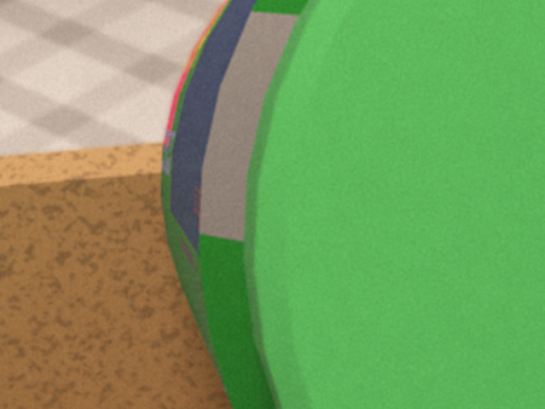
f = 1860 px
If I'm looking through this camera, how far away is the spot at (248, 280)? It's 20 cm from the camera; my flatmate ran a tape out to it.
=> 20 cm.
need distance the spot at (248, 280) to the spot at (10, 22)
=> 48.7 cm.
